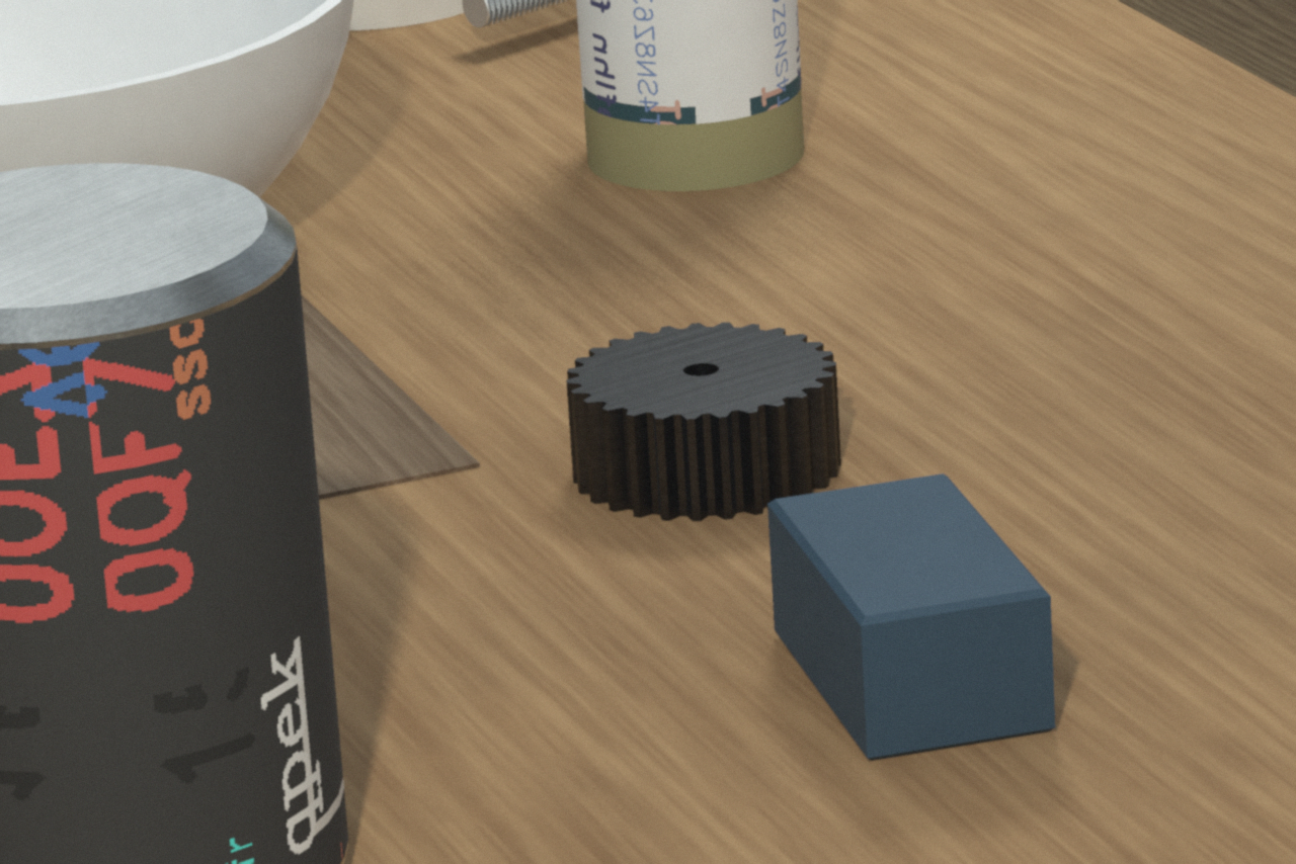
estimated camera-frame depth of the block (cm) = 90.4
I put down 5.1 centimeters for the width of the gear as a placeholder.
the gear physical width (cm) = 5
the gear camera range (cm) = 100.9
